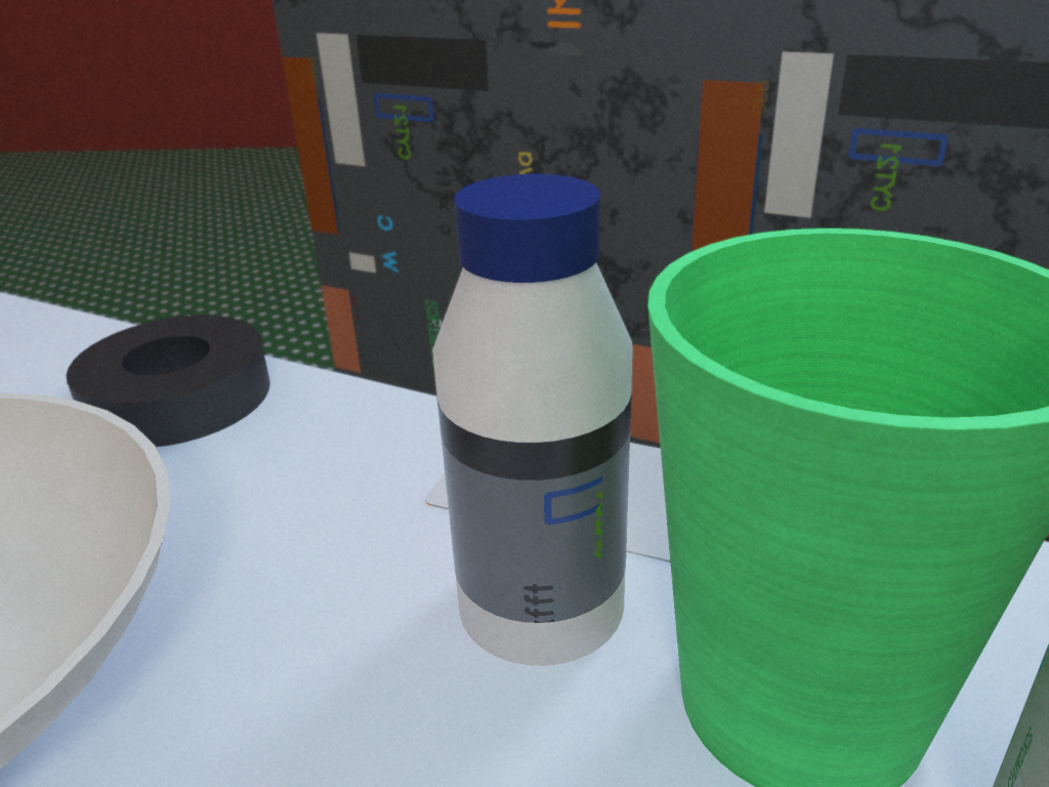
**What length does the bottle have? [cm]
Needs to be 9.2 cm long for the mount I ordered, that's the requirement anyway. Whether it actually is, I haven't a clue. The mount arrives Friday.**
11.8

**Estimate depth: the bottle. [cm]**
17.7

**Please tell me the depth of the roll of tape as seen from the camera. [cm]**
30

